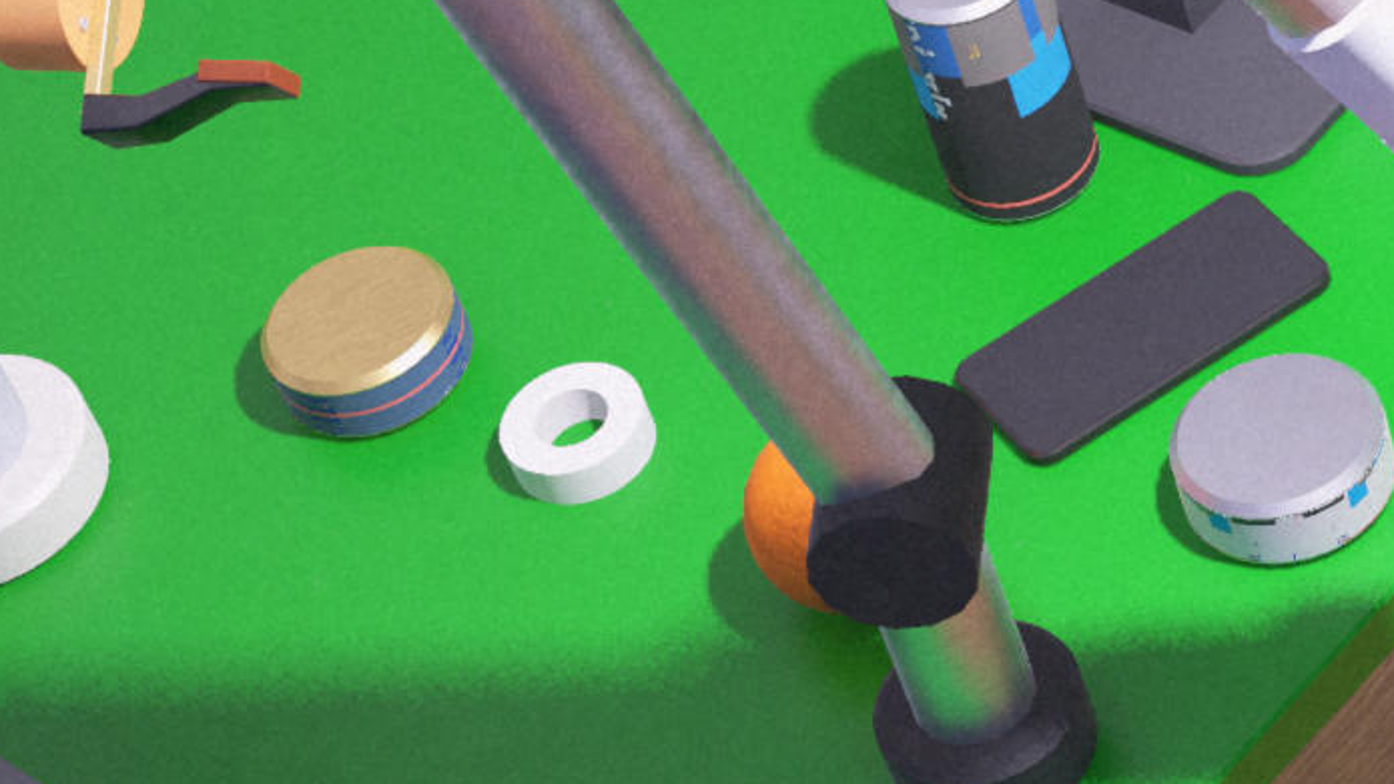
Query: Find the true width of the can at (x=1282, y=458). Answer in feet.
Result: ~0.3 feet
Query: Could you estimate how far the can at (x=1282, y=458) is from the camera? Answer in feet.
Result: ~6.1 feet
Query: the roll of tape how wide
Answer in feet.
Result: ~0.2 feet
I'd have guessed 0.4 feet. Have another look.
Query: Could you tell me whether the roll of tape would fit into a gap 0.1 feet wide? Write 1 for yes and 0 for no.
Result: 0
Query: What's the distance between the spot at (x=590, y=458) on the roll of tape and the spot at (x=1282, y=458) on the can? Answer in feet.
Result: ~1 foot
